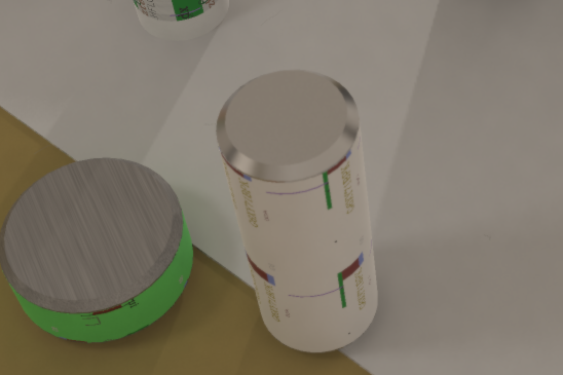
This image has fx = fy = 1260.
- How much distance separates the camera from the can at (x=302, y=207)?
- 46.2 cm
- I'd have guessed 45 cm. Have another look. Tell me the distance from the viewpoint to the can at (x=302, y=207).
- 46.2 cm
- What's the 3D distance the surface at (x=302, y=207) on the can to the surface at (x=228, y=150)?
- 3.4 cm
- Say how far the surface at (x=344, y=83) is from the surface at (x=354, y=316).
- 15.4 cm
